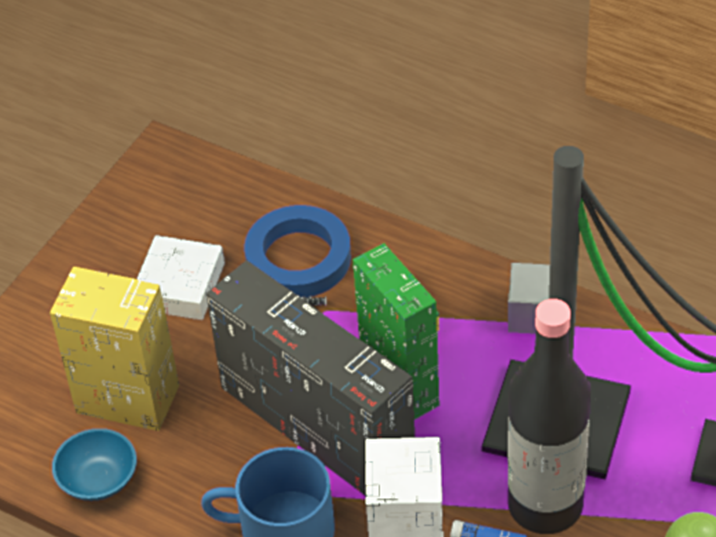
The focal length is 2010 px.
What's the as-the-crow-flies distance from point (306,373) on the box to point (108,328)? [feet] 0.7 ft
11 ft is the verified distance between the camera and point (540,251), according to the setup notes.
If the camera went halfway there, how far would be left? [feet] 5.5 ft
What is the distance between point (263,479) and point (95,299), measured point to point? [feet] 0.8 ft
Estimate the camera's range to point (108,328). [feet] 6.5 ft
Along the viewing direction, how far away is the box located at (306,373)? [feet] 6.4 ft
